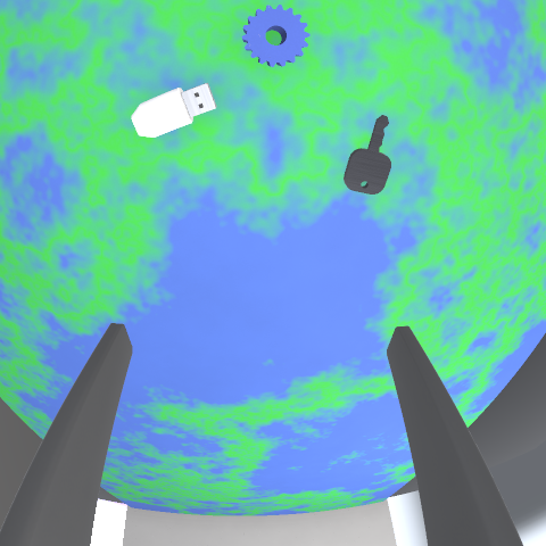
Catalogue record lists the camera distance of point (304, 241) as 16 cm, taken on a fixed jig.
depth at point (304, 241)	16 cm
